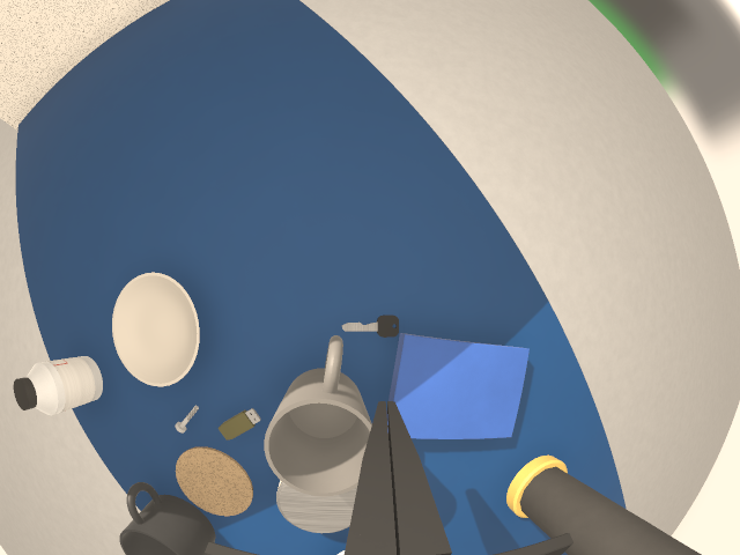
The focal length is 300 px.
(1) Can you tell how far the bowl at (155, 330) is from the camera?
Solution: approx. 10 inches
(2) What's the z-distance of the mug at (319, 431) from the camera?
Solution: approx. 10 inches
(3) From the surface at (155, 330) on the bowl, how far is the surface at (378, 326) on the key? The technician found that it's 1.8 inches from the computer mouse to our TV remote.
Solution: approx. 9 inches
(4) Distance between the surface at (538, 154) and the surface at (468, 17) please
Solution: approx. 41 inches
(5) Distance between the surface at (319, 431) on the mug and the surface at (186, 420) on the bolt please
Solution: approx. 5 inches
